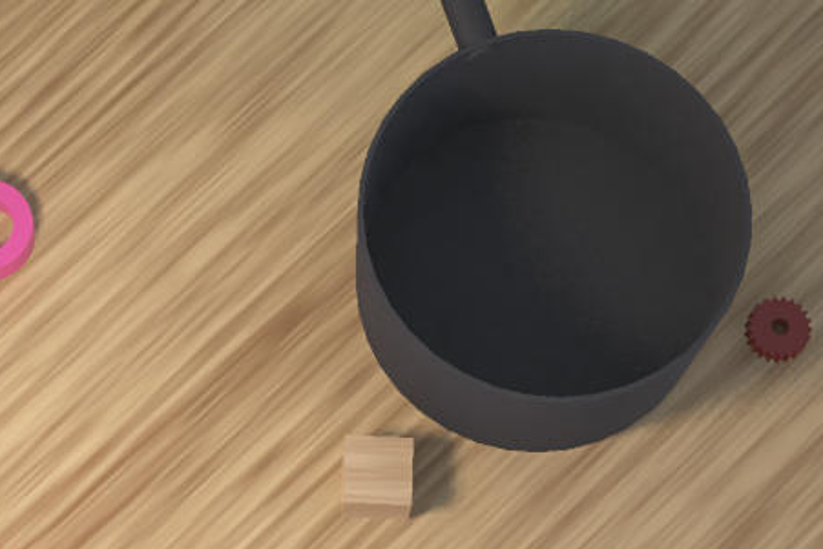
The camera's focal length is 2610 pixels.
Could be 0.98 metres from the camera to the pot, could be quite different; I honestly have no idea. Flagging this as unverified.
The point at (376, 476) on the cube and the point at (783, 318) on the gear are 0.24 metres apart.
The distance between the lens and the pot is 1.43 metres.
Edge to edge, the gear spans 0.03 metres.
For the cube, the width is 0.04 metres.
